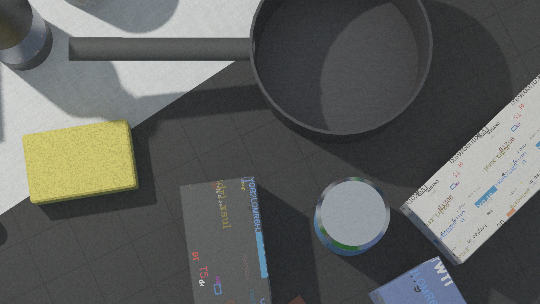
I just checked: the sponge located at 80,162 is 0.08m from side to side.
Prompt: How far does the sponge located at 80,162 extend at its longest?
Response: 0.12m.

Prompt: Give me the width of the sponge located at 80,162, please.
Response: 0.08m.

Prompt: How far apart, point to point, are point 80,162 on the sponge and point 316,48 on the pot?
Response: 0.3m.

